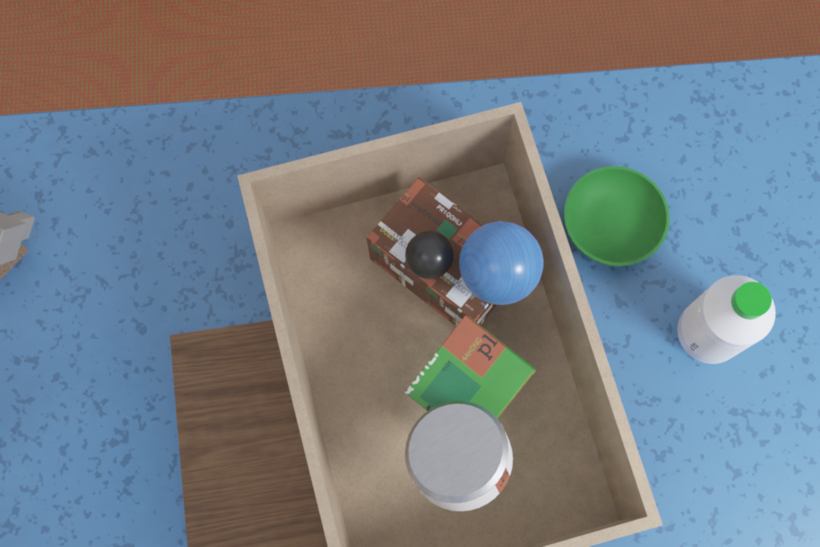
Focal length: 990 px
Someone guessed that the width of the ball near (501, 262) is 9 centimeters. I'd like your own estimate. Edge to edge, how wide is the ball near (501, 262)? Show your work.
Distance ≈ 83.2 cm
Edge pixels: (471, 292), (530, 234)
Apparent span = √((530 - 471)² + (292 - 234)²) = 83 px
True span = distance · apparent span / focal length = 83.2 · 83 / 990 = 7.0 cm
